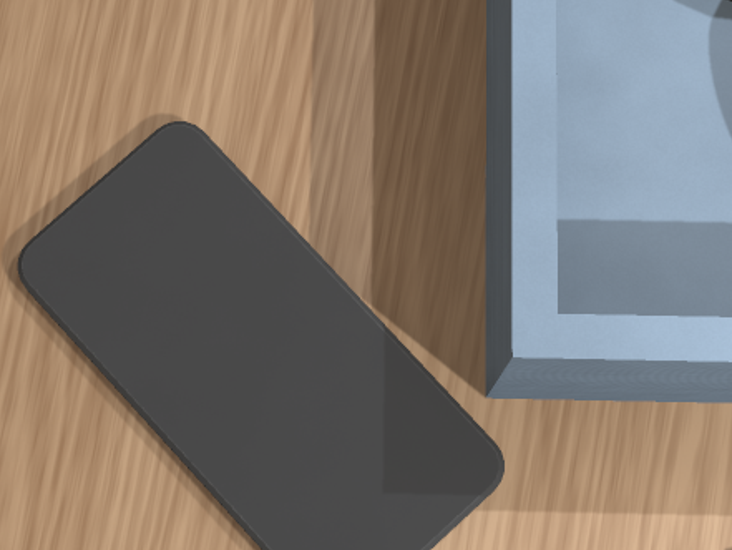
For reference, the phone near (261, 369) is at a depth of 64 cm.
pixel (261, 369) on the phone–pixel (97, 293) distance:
6 cm
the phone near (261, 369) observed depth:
64 cm
